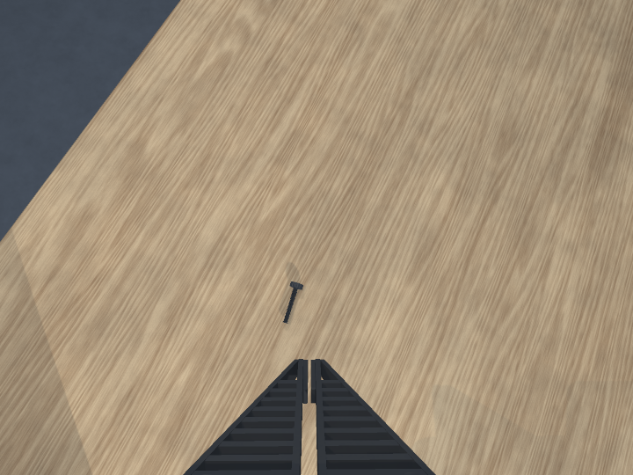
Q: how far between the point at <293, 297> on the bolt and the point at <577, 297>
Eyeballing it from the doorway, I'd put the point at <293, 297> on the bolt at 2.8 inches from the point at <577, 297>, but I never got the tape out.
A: about 11.4 inches
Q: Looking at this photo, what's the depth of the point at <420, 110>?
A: about 16.2 inches
